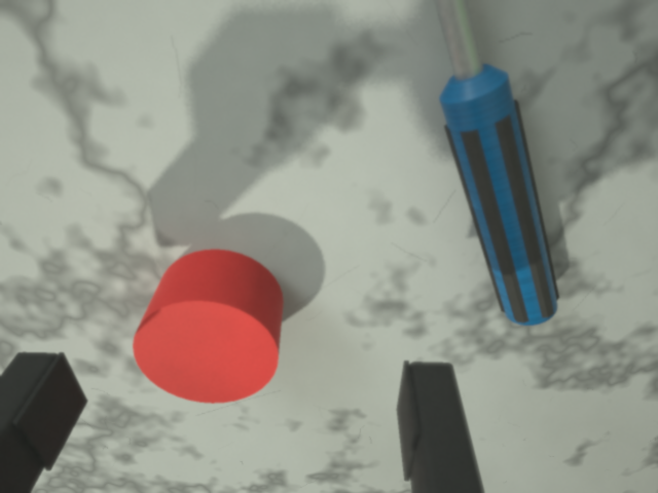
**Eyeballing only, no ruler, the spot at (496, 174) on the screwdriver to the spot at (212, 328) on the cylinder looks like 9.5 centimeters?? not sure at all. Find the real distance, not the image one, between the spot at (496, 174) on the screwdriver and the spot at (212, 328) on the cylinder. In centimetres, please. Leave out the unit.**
8

